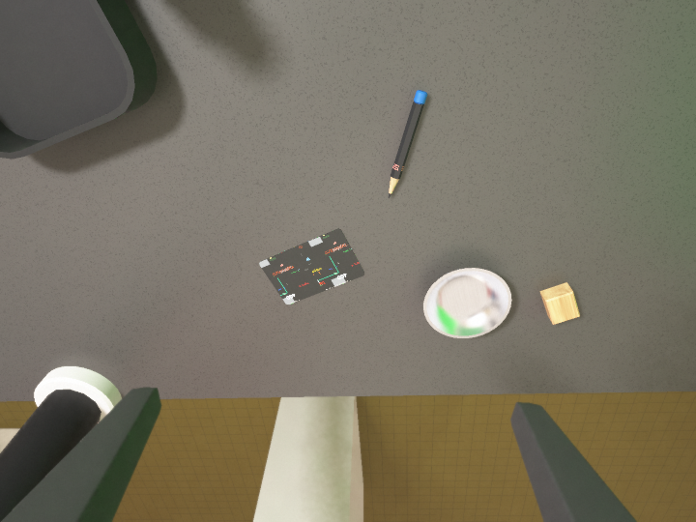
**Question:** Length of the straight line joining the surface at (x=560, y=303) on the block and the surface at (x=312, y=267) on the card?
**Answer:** 228 millimeters.

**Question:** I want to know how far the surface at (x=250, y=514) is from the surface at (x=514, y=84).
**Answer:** 2093 millimeters.

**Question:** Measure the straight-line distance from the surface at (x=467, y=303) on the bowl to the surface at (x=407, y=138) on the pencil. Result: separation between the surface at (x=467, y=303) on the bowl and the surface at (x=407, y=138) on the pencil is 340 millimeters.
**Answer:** 340 millimeters.

